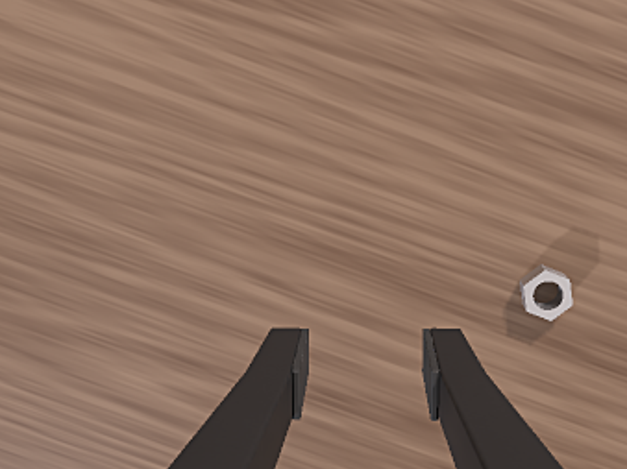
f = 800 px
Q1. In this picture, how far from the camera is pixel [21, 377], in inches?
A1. Approximately 9.7 inches

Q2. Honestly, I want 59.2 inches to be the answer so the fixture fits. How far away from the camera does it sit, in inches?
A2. Approximately 9.7 inches

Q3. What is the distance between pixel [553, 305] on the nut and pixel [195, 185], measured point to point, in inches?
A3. Approximately 4.2 inches

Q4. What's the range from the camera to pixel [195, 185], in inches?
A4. Approximately 9.1 inches

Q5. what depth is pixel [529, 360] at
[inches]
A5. Approximately 9.1 inches

